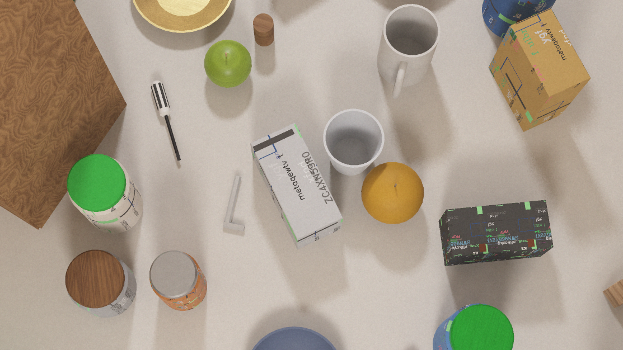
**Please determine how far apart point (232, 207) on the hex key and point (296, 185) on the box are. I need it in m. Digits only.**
0.1

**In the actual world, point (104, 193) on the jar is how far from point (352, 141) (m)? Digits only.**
0.4

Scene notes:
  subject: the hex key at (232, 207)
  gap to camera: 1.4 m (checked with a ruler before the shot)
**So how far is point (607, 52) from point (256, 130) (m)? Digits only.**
0.5

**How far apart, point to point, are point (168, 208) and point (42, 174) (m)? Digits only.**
0.2

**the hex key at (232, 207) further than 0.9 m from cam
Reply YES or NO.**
YES

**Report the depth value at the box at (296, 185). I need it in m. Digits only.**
1.3

